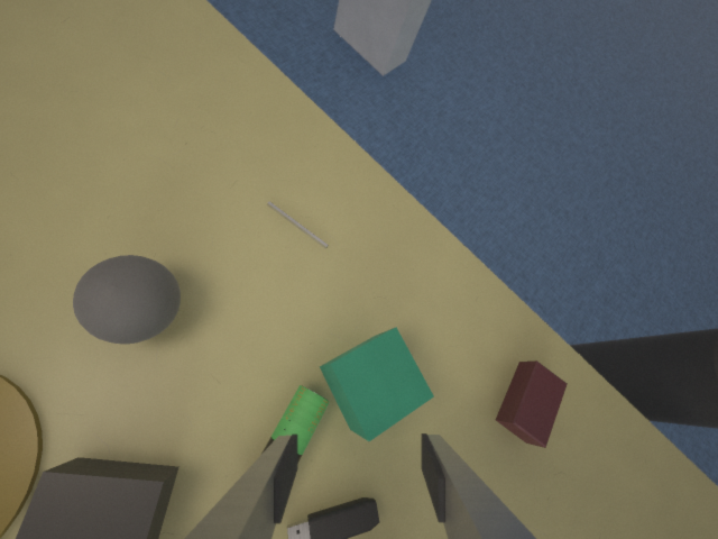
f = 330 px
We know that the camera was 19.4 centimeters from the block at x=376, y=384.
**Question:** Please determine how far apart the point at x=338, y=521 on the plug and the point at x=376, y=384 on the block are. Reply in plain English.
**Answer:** I get 8.9 centimeters.

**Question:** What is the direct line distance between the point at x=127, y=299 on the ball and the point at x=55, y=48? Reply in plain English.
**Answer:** I get 23.9 centimeters.

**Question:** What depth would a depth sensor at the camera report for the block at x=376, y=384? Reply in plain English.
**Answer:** 19.4 centimeters.

